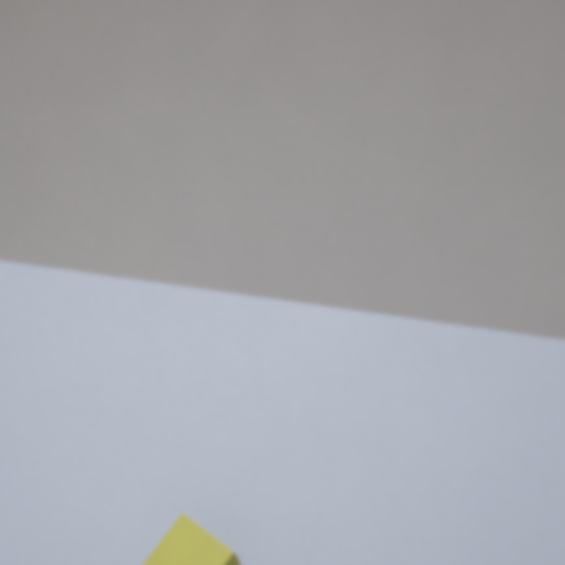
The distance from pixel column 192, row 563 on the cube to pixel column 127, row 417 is 8 centimeters.
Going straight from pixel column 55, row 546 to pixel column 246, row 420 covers 9 centimeters.
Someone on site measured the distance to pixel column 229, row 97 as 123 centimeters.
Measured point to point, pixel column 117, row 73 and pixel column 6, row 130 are 18 centimeters apart.
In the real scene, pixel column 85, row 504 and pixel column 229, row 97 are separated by 96 centimeters, point to point.
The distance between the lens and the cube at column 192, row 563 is 30 centimeters.
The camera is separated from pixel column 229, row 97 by 123 centimeters.
